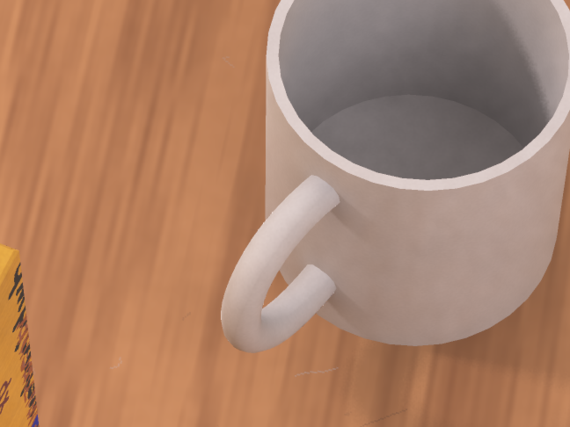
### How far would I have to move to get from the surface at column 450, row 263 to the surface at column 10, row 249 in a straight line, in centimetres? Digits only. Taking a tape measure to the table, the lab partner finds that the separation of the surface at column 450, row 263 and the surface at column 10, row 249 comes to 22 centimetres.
22

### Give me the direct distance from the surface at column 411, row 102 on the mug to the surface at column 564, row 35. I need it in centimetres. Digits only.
9.3

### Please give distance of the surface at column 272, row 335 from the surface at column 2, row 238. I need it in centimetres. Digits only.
9.6

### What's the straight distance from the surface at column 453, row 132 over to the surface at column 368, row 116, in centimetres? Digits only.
2.5

